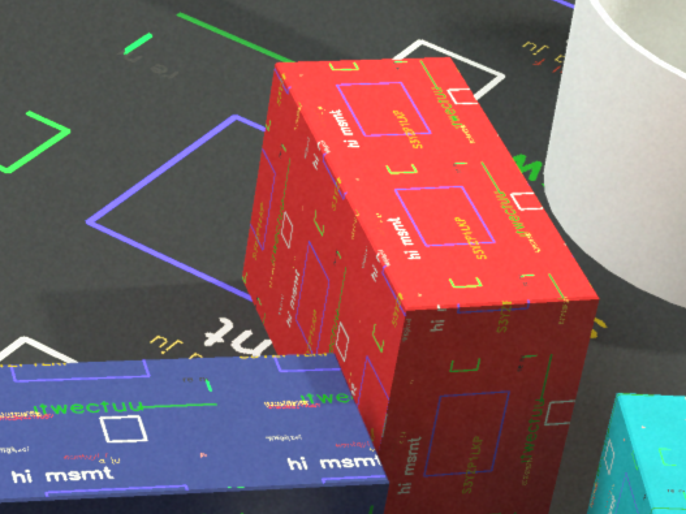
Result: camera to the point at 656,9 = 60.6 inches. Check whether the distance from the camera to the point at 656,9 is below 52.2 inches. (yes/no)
no

